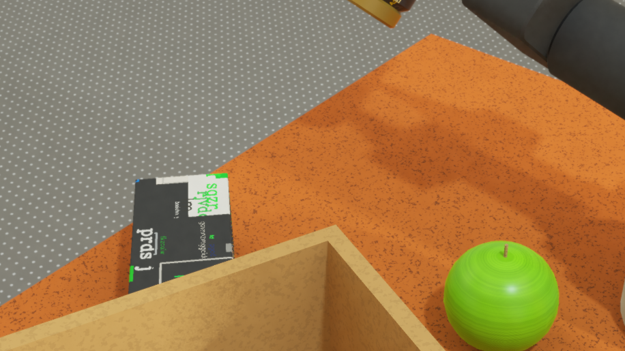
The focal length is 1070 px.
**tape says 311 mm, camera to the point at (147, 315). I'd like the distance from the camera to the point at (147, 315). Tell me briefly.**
311 mm, as you mentioned.

